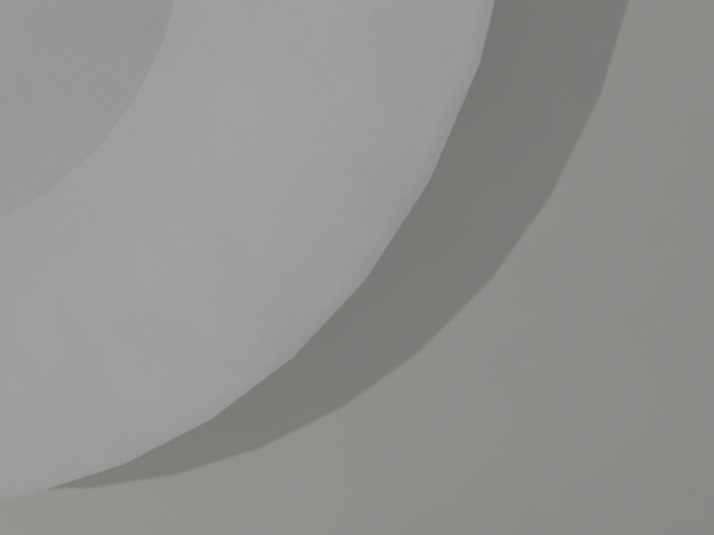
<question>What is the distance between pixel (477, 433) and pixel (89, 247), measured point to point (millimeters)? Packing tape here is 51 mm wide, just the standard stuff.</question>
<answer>About 99 mm.</answer>
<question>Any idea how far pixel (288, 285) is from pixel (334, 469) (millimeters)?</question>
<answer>Roughly 64 mm in a straight line.</answer>
